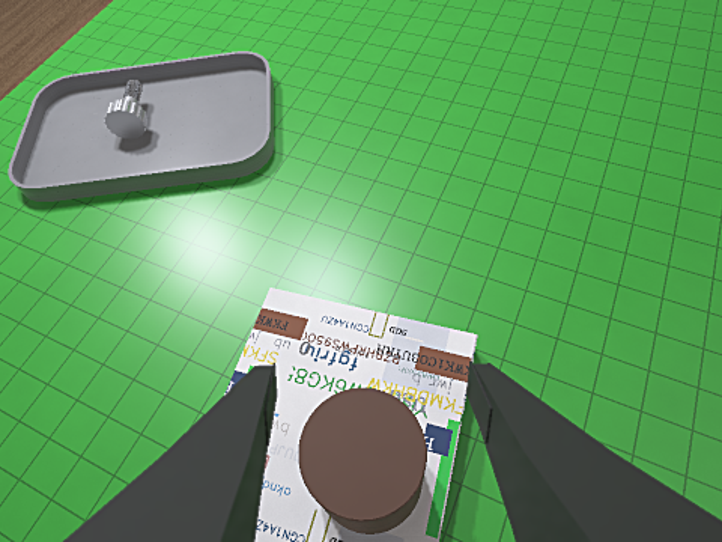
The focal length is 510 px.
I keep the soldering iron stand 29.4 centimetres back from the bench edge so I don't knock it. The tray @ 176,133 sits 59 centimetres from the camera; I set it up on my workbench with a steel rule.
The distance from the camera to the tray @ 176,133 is 59 centimetres.
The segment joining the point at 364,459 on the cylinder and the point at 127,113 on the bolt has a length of 46.9 centimetres.
